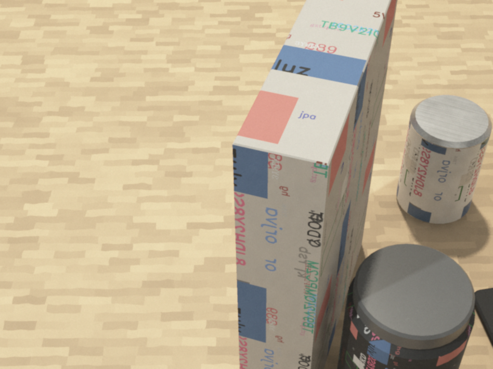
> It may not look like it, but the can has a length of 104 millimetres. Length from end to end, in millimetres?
104 millimetres
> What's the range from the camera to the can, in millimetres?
about 587 millimetres
